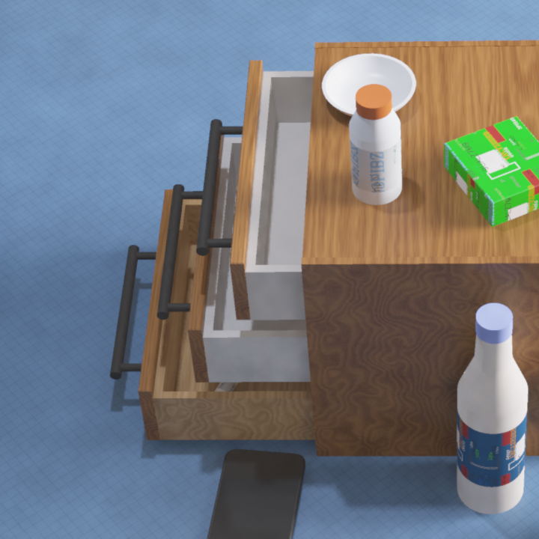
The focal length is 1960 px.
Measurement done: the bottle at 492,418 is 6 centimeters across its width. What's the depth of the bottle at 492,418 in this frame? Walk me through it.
Actual size = 6.0 cm, as given
Edges: (457, 408), (526, 408)
Apparent size = 526 − 457 = 69 px
Distance from the camera = focal length × actual size ÷ apparent size = 1960 × 6.0 ÷ 69 = 170.4 cm
